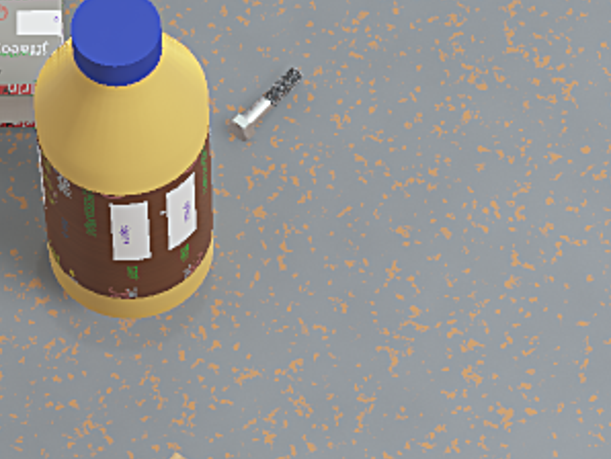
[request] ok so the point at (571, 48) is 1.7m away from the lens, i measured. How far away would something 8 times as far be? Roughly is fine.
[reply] That comes to 13.6m.
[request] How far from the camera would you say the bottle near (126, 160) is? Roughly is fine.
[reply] 1.5m.
